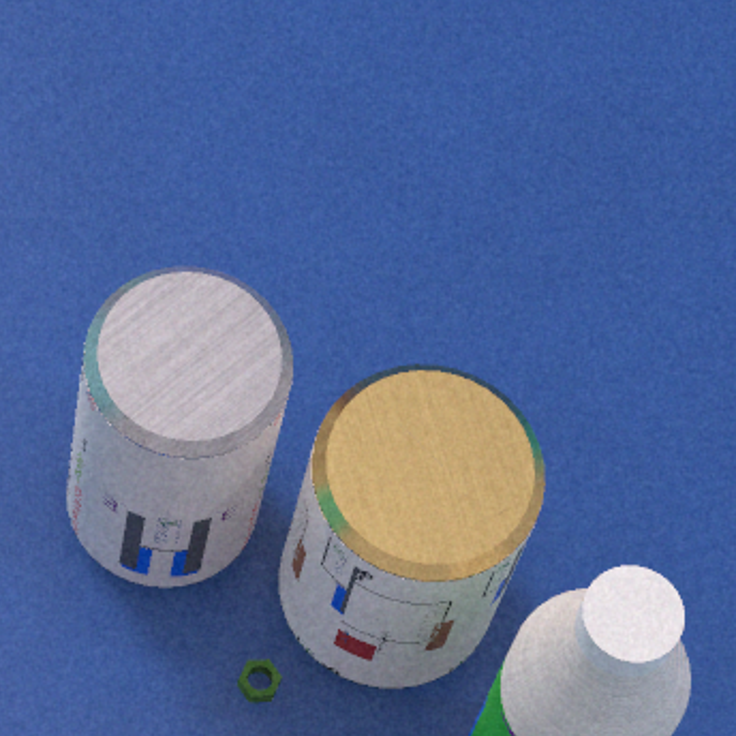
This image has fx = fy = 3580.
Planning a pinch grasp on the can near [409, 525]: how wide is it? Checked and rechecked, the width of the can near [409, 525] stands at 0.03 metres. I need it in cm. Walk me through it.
Real span: about 3.0 cm (as stated)
So the width is 3.0 cm.
